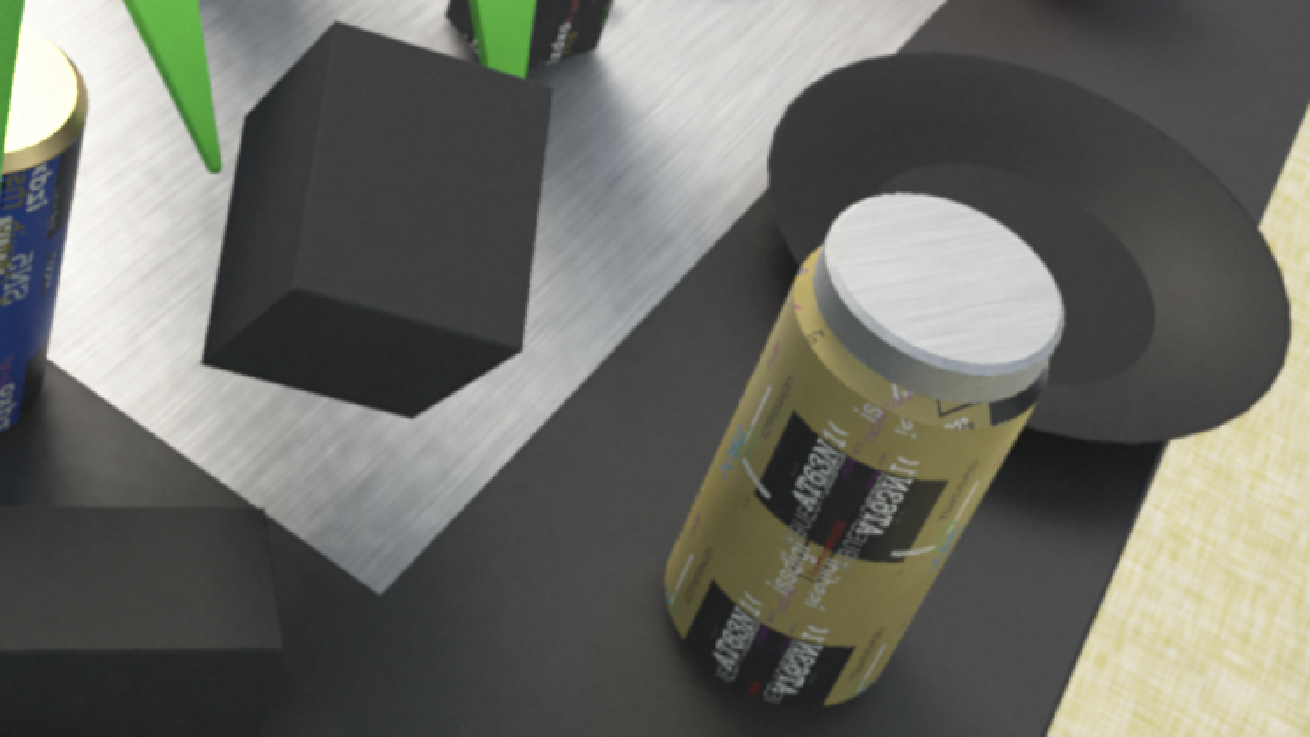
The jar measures 0.07 m across.
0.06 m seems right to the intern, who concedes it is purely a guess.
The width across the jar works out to 0.07 m.
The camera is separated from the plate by 0.92 m.
